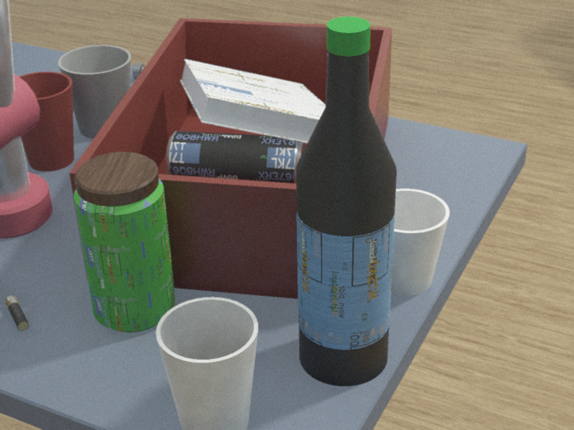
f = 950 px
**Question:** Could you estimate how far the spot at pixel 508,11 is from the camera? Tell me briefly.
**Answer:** Its depth is about 139.3 in.

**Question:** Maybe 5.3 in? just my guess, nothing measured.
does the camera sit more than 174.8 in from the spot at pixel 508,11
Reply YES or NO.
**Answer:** NO

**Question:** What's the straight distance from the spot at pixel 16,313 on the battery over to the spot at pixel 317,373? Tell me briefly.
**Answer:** That's roughly 11.1 in.

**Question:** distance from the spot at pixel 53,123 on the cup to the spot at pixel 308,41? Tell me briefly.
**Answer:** 12.5 in

